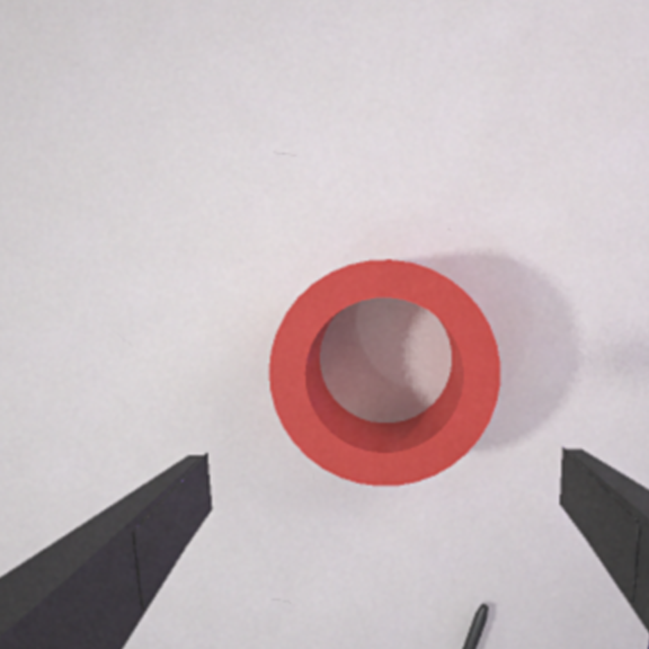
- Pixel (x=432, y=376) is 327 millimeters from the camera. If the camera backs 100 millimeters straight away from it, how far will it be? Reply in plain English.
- That comes to 427 millimeters.
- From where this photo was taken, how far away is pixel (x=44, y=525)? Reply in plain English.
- The depth at pixel (x=44, y=525) is 382 millimeters.
